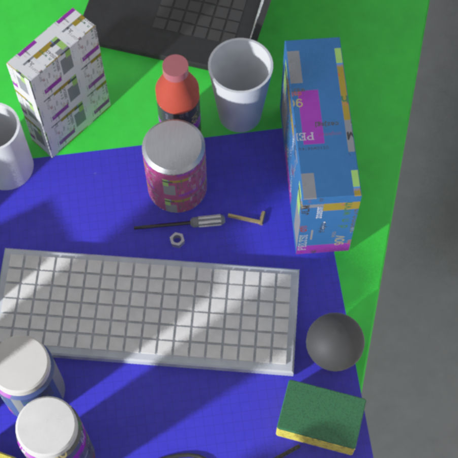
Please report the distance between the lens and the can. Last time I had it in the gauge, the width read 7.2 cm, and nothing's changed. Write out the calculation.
Physical size = 7.2 cm, as given
Endpoints: (145, 169), (206, 162)
Apparent size = √((206 - 145)² + (169 - 162)²) = 61 px
Focal length ≈ 1110 px
Depth = focal length · physical size / apparent size = 1110 · 7.2 / 61 = 131.0 cm
